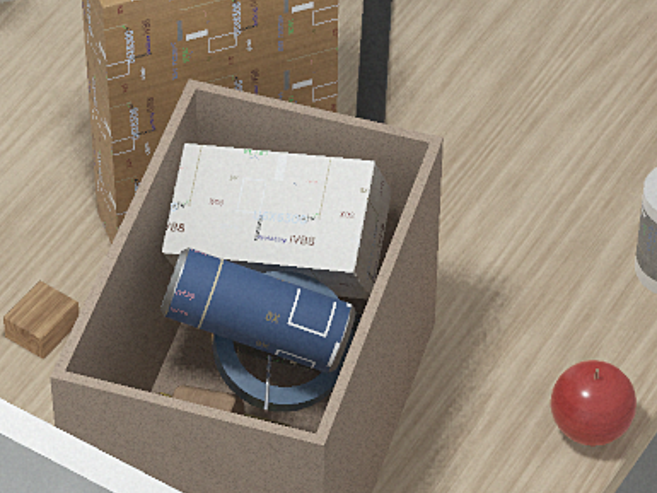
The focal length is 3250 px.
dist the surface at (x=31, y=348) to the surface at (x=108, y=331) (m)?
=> 0.21
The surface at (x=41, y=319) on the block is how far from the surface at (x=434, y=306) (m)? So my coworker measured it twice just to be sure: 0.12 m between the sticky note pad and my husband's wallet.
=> 0.31
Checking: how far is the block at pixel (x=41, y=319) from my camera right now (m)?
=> 2.55
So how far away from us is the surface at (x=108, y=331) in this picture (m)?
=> 2.36
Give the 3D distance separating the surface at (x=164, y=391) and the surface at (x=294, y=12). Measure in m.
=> 0.31
